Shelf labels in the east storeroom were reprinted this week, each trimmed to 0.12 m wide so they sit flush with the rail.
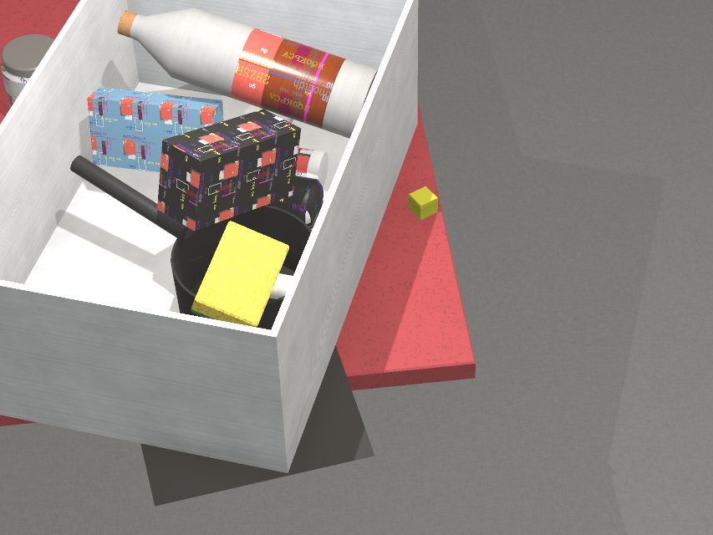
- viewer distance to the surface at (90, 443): 2.84 m
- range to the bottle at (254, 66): 1.9 m
